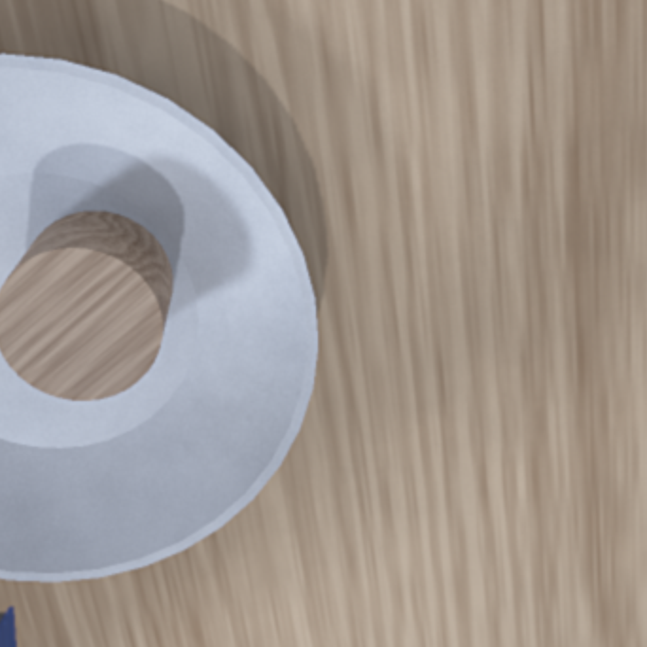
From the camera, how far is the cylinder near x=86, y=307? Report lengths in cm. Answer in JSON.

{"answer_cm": 22.1}

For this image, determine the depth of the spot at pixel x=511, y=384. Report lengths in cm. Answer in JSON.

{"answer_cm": 28.1}

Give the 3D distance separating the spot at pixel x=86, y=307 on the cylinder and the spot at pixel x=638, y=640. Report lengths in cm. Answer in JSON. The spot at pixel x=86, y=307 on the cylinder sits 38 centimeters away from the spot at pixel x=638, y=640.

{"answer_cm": 38}

